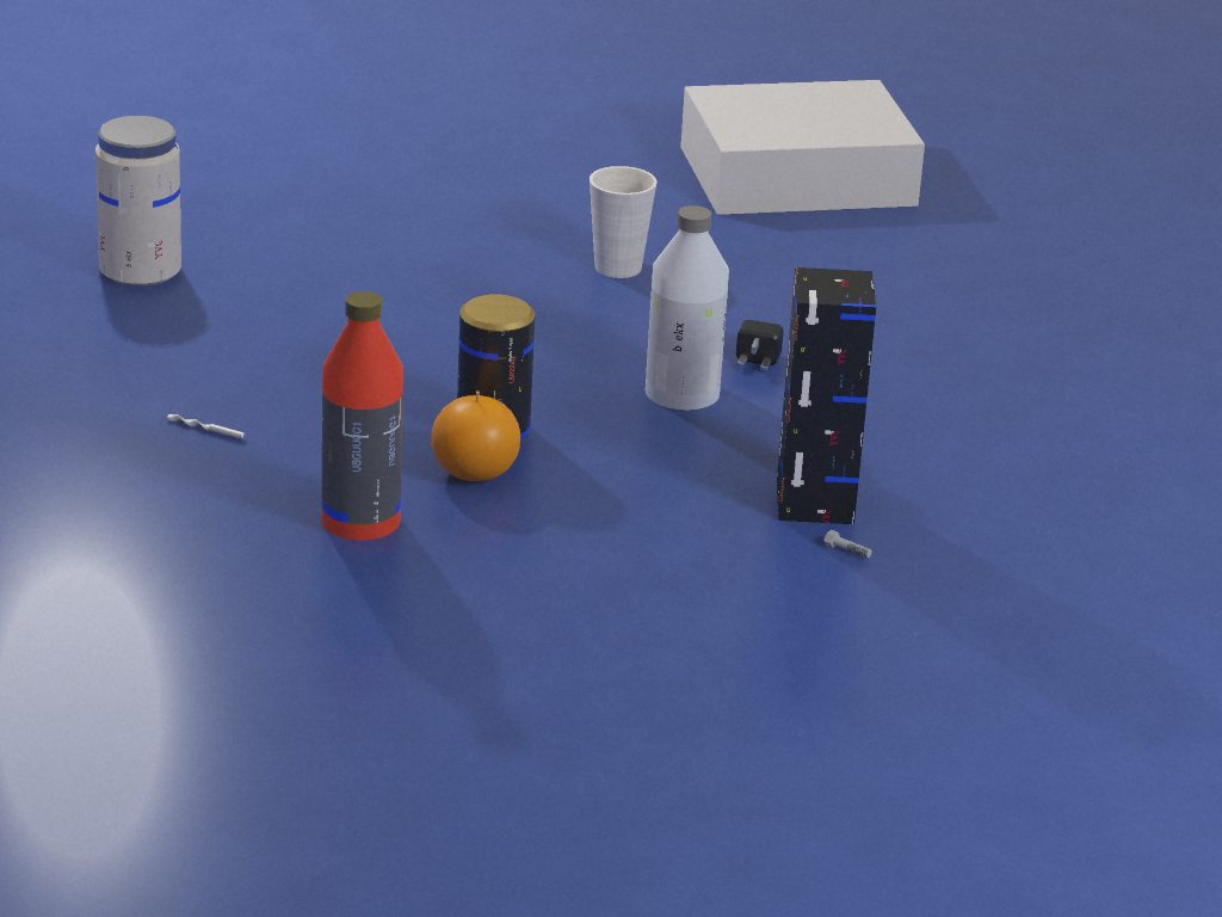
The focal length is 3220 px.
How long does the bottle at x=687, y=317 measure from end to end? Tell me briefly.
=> It measures roughly 19 cm.
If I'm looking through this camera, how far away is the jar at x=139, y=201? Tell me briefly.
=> It's roughly 304 cm from the lens.
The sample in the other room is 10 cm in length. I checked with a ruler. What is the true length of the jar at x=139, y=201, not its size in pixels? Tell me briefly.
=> around 16 cm
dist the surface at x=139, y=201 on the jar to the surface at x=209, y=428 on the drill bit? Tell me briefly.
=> Approximately 31 cm.
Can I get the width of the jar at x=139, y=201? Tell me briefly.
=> 8 cm, roughly.
